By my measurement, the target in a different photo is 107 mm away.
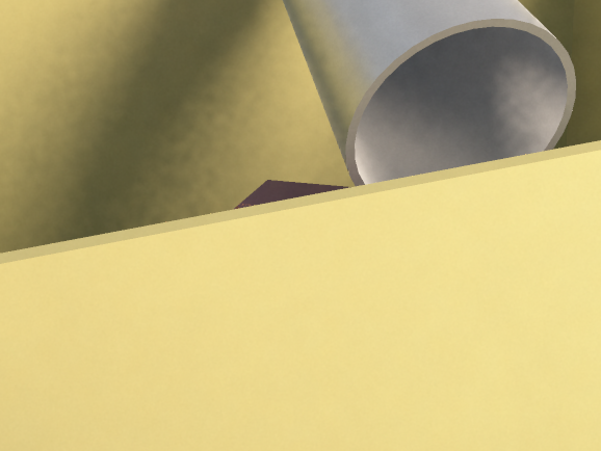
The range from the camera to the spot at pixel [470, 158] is 741 mm.
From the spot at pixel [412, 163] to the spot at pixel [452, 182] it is 162 mm.
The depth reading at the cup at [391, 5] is 695 mm.
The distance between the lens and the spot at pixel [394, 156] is 741 mm.
